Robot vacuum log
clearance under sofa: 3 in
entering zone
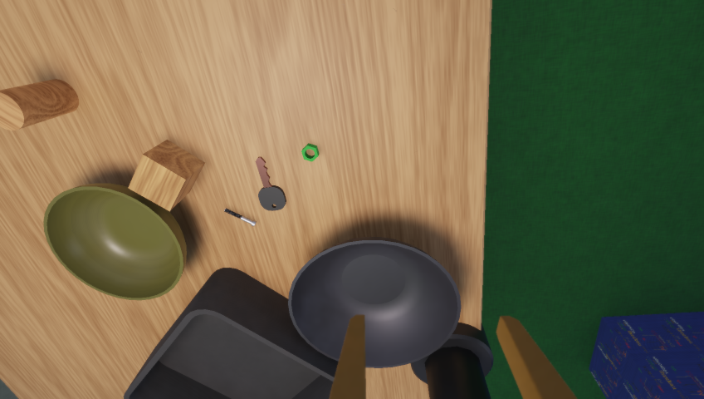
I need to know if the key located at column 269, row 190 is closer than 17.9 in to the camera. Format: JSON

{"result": true}

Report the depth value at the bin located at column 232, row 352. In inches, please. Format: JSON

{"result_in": 16.8}

